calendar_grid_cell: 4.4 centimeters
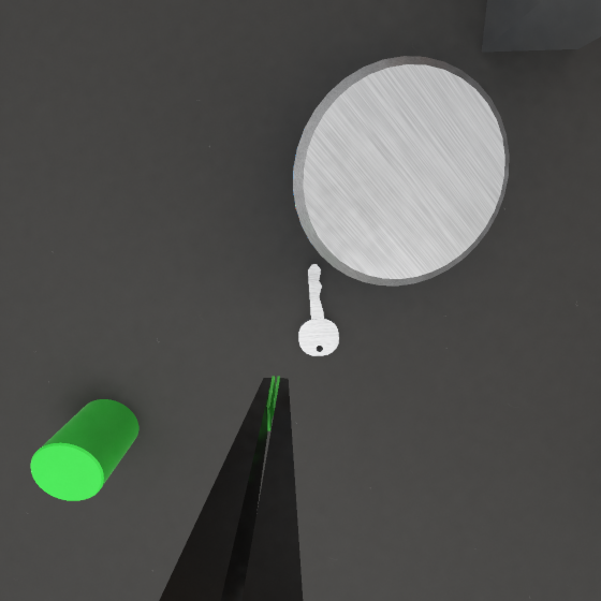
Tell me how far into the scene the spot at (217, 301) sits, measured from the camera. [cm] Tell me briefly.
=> Somewhere near 17.4 cm.
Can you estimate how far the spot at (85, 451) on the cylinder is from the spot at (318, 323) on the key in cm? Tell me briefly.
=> Approximately 13.1 cm.
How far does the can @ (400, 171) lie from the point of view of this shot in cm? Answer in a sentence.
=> The can @ (400, 171) sits about 12.3 cm away.
